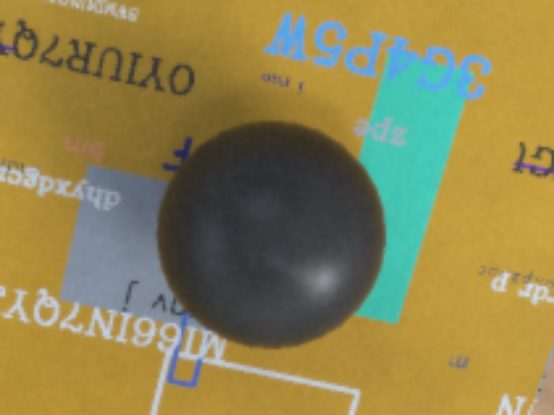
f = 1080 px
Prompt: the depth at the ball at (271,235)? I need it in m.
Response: 0.183

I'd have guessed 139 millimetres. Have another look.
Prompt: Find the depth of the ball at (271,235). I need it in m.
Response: 0.183

